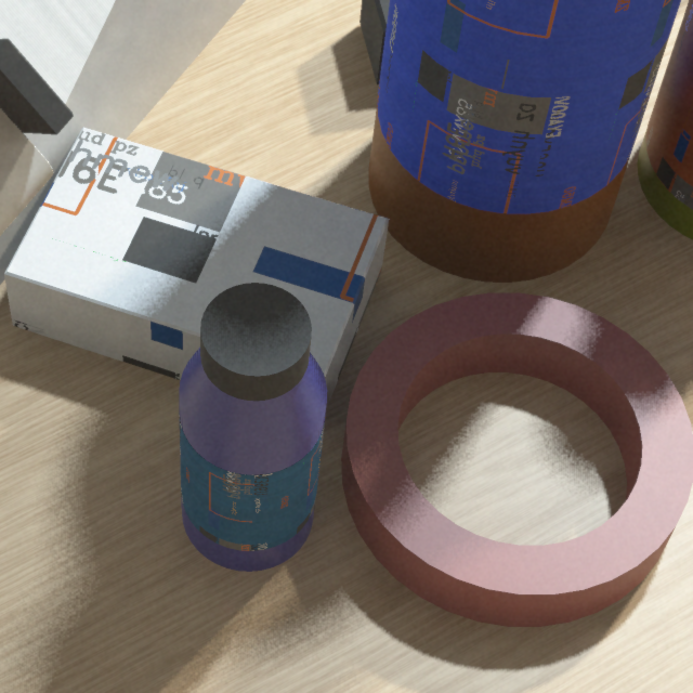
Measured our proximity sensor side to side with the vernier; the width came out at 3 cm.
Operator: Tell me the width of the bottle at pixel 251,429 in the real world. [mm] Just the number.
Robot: 41
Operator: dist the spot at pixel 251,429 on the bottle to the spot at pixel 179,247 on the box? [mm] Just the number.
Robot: 113
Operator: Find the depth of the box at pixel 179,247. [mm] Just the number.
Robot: 584
